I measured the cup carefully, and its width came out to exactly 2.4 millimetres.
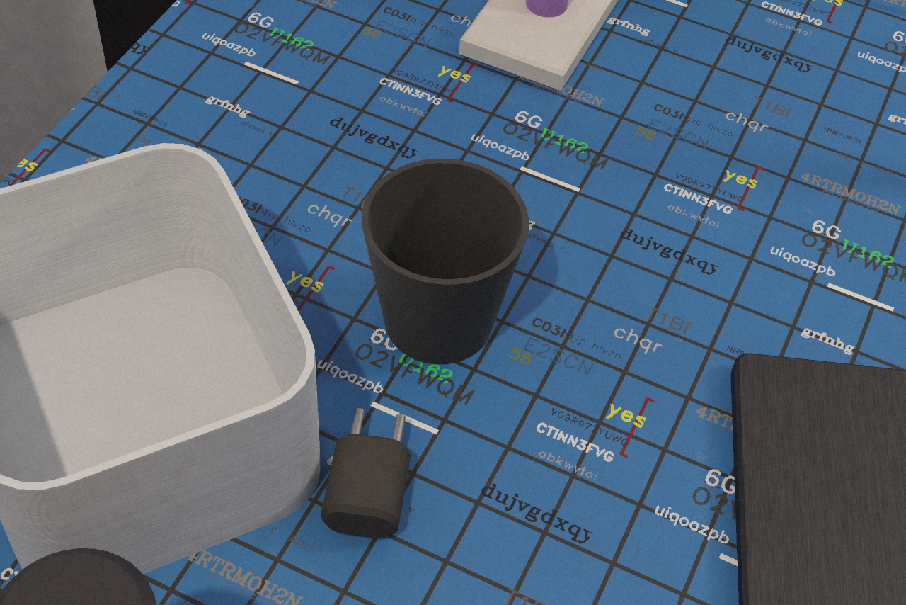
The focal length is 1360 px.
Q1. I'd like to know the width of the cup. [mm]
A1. That 2.4 millimetres doesn't fit this picture. I'd estimate 70 millimetres.

